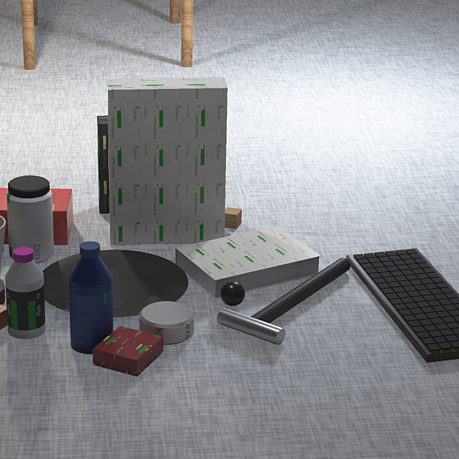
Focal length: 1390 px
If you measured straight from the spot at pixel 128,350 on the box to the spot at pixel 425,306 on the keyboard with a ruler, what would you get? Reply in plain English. In the real scene, the spot at pixel 128,350 on the box and the spot at pixel 425,306 on the keyboard are separated by 1.6 ft, point to point.
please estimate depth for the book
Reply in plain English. Seen from the camera, the book lies at a depth of 7.6 ft.
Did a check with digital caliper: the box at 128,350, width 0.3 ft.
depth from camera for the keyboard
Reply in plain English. The range from the camera to the keyboard is 7.6 ft.
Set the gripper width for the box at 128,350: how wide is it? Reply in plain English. The box at 128,350 measures 0.3 ft across.
